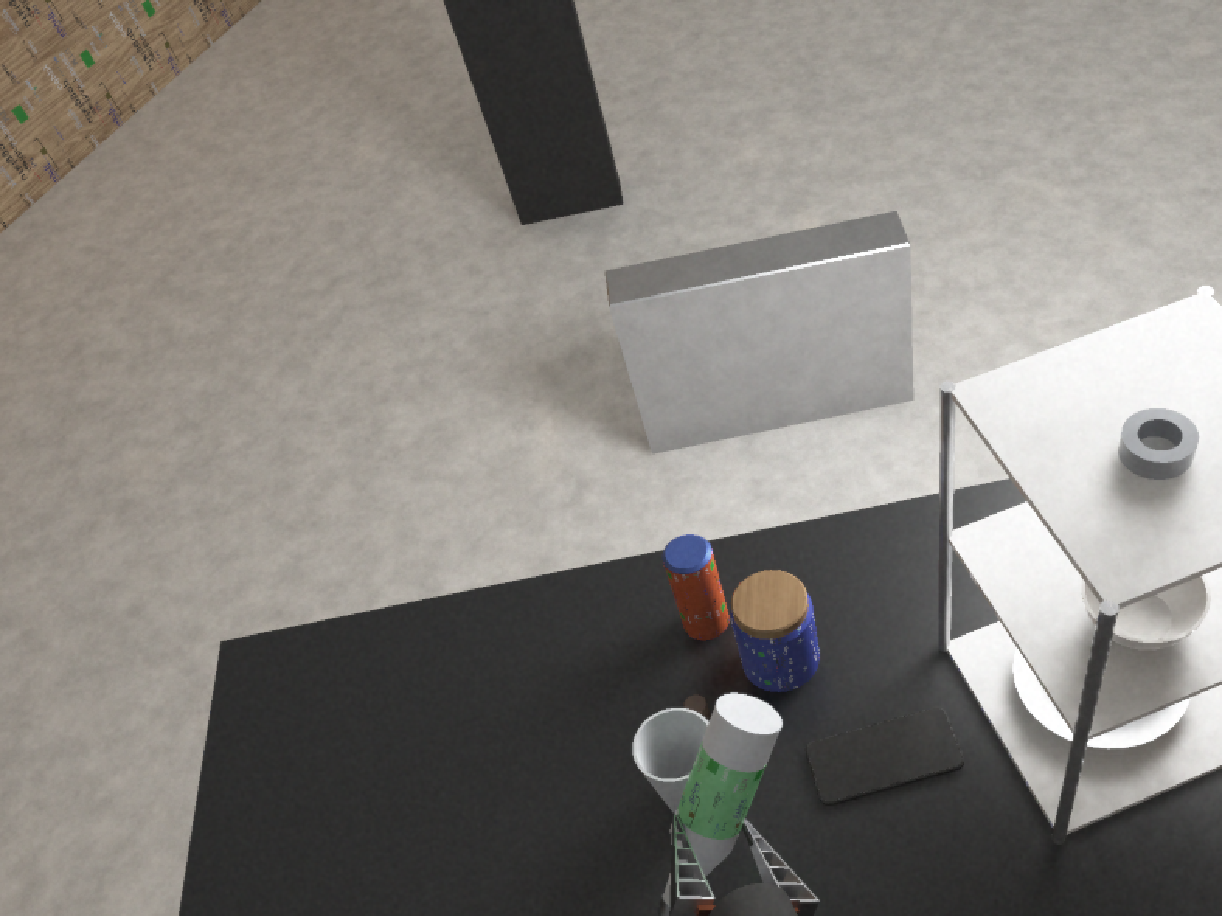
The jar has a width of 3 inches.
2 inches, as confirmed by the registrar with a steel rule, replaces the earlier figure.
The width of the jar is 2 inches.
